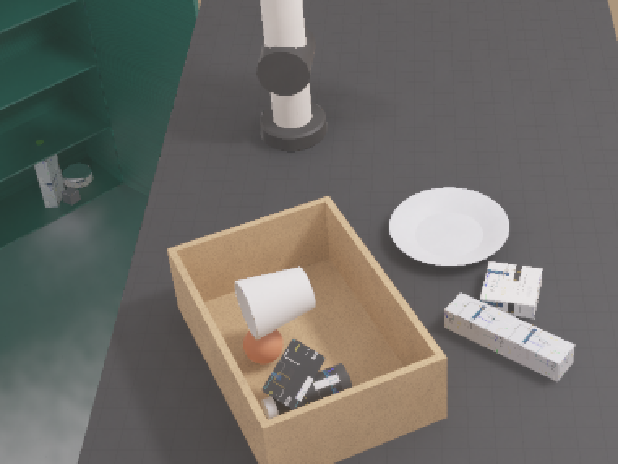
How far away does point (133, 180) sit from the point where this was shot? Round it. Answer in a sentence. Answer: Relative to the camera, point (133, 180) sits at a depth of 3.5 m.
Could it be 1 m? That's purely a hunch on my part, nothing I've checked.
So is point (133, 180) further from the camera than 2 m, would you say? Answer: yes
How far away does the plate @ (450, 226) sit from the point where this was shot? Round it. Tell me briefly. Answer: The camera is separated from the plate @ (450, 226) by 2 m.
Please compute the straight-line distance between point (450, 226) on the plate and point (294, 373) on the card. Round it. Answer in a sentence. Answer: The Euclidean distance from point (450, 226) on the plate to point (294, 373) on the card measures 0.4 m.
